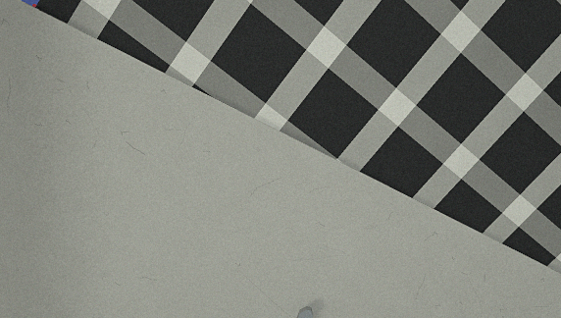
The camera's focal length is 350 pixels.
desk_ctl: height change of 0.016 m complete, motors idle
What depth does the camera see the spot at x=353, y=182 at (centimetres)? I'd estimate 15.8 centimeters.
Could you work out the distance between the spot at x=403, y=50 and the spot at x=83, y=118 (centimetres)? I get 13.9 centimeters.
